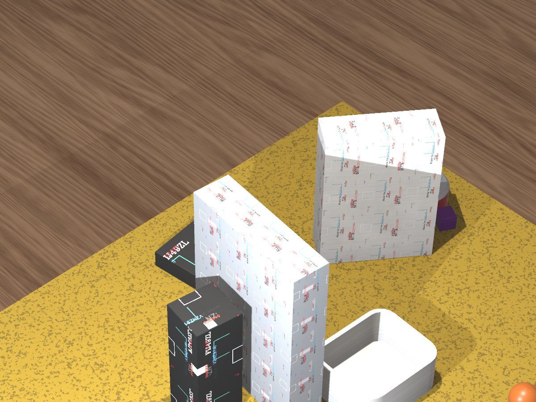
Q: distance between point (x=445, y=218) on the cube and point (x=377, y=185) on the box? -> 0.6 ft
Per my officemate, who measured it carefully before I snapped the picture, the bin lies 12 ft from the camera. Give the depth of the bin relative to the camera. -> 12 ft
